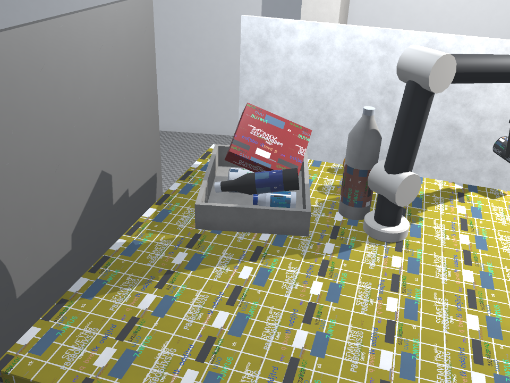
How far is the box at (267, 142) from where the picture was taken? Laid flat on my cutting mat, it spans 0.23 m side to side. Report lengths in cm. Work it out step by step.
Actual span ~ 23.0 cm, as given
Opposite edges: (235, 131), (303, 158)
Apparent span = sqrt((303 - 235)**2 + (158 - 131)**2) = 73 px
Focal length ~ 520 px
Distance = focal length * actual span / apparent span = 520 * 23.0 / 73 = 163.8 cm
